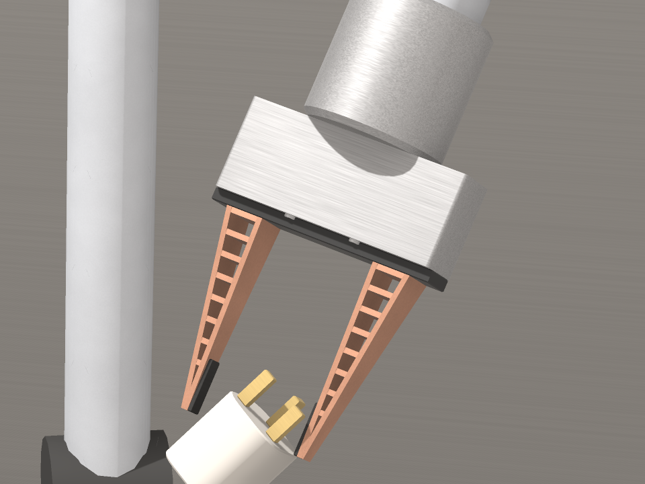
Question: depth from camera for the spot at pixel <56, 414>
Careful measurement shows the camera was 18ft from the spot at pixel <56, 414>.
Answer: The stated value is 18ft.

